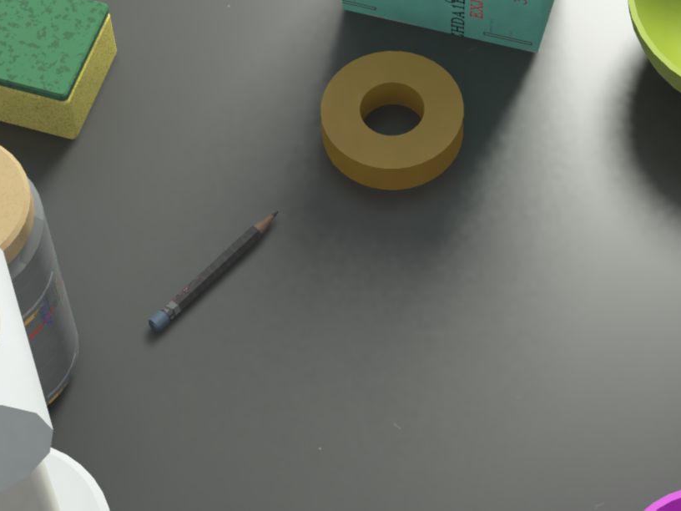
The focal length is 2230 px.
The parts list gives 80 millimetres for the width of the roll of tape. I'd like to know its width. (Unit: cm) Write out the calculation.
Actual size ≈ 8.0 cm (from the question)
There's nothing to calculate: the width is 8.0 cm.
